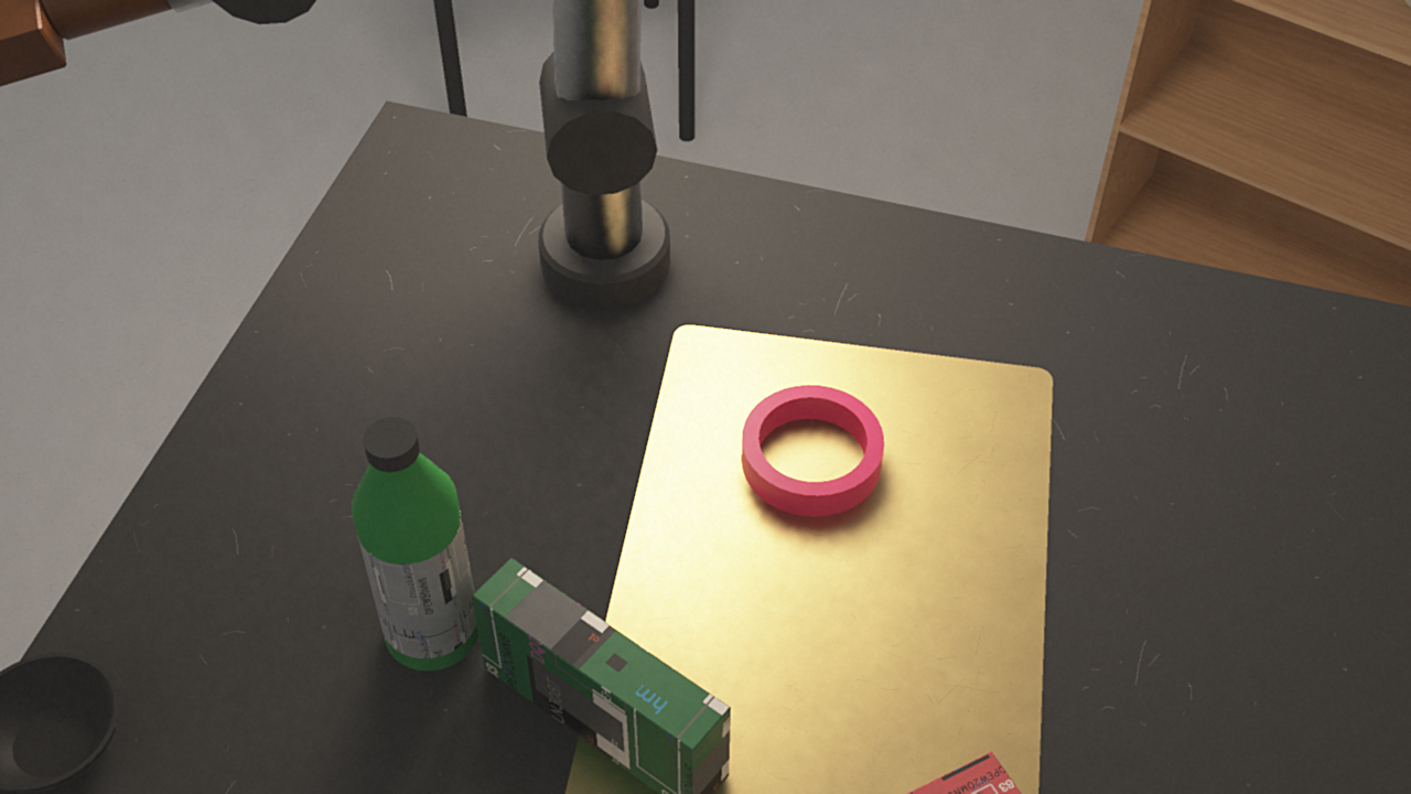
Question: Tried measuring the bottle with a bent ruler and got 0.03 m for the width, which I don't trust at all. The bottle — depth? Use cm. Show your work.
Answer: Actual span ≈ 6.0 cm
Opposite edges: (362, 553), (463, 533)
Span in the image = sqrt((463 - 362)^2 + (553 - 533)^2) = 103 px
Focal length ≈ 1660 px
Depth = focal length * actual span / span in the image = 1660 * 6.0 / 103 = 96.7 cm
